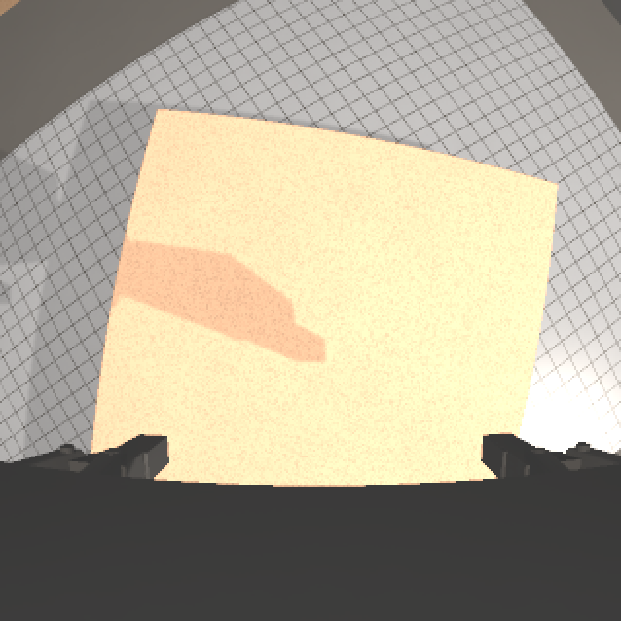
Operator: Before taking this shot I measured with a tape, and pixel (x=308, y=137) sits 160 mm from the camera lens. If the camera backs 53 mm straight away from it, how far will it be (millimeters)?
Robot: That comes to 213 mm.
